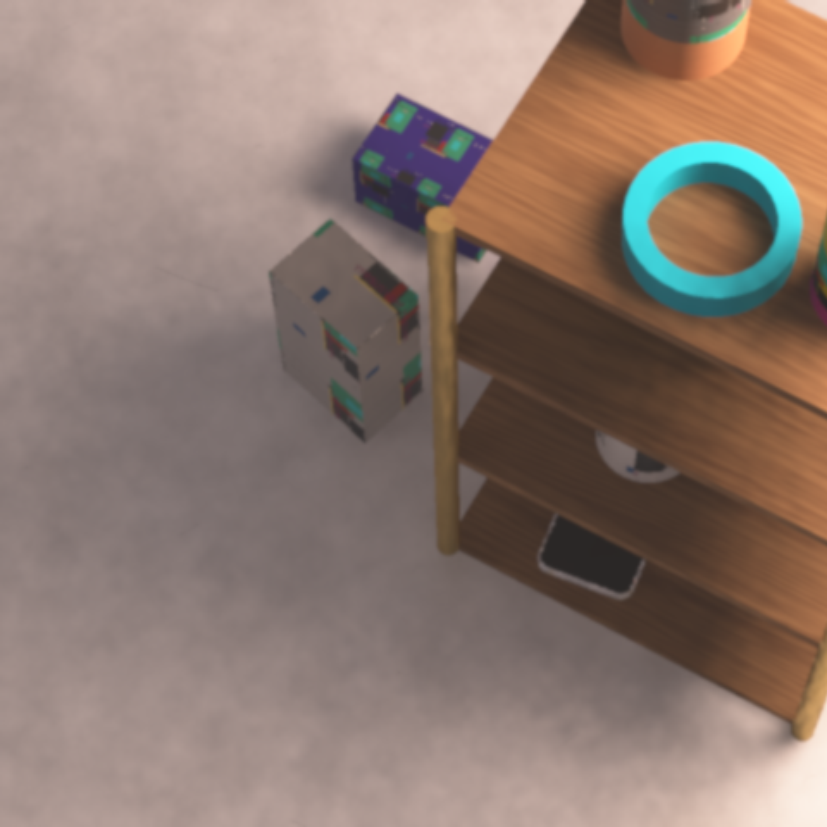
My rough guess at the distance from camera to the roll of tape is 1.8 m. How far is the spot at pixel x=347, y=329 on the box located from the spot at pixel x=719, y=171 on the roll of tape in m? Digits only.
0.43

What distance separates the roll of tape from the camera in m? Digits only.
1.52

